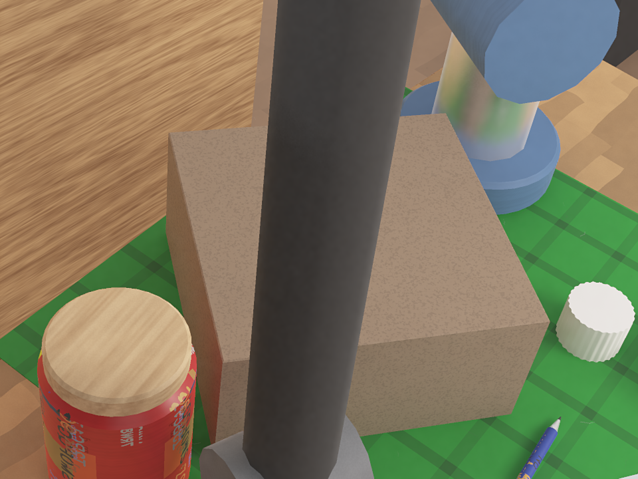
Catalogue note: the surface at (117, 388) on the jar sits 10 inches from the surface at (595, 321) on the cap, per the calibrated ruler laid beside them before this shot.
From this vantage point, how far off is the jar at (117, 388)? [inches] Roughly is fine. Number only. 16
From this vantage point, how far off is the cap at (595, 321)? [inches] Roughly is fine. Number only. 21
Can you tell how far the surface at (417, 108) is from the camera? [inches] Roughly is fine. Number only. 25
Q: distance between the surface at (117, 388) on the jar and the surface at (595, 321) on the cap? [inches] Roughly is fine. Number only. 10
